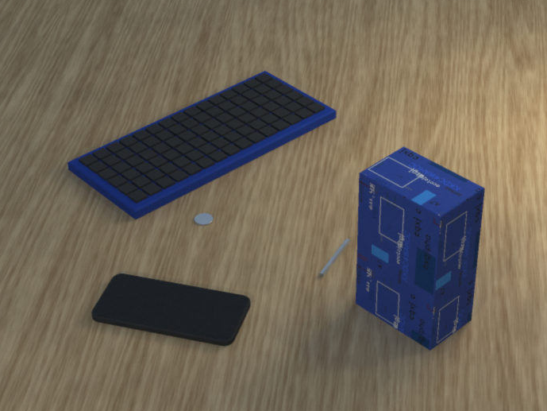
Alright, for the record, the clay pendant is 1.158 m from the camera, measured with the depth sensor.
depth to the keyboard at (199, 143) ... 1.464 m
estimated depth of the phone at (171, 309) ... 1.242 m
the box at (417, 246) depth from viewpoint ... 1.145 m
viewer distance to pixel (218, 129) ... 1.486 m
